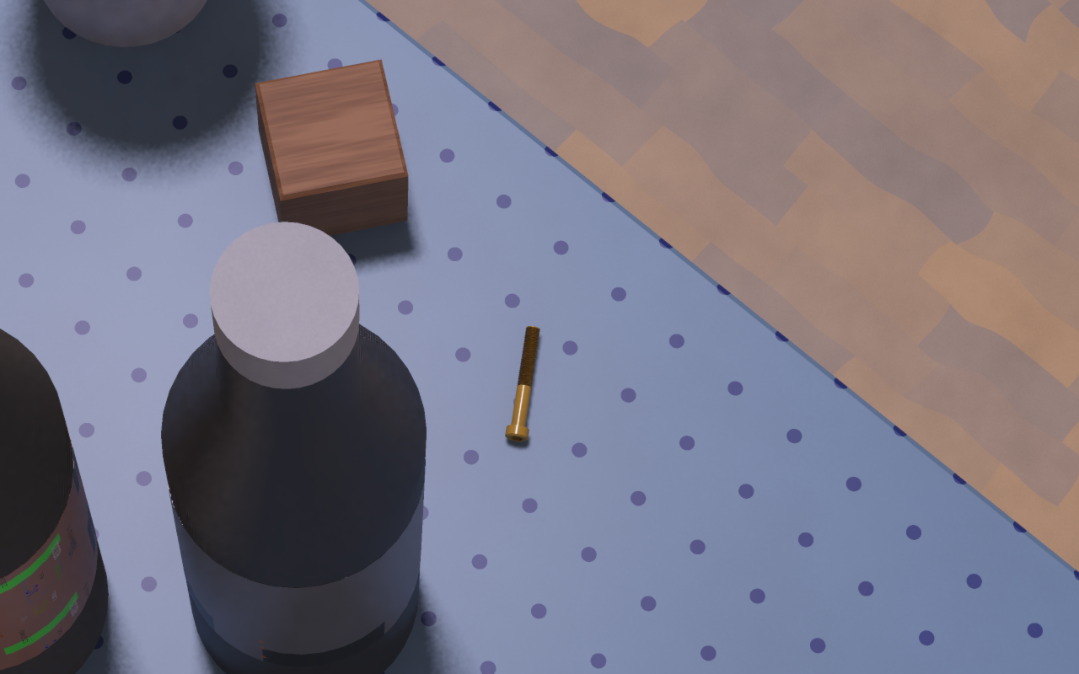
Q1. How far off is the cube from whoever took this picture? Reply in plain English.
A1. Roughly 924 millimeters from the viewpoint.

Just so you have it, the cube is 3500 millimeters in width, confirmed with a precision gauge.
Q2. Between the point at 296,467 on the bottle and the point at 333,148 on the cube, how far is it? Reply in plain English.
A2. Somewhere around 189 millimeters.

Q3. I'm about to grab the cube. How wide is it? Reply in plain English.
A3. About 36 millimeters, going by the photo. Is 3500 millimeters a typo?

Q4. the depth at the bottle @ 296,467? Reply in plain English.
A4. Roughly 752 millimeters.

